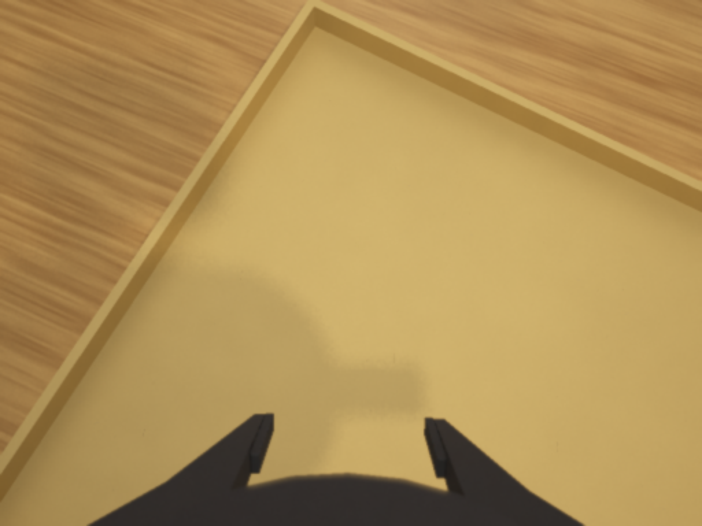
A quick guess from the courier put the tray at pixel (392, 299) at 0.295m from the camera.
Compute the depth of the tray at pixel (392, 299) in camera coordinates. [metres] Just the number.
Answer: 0.185
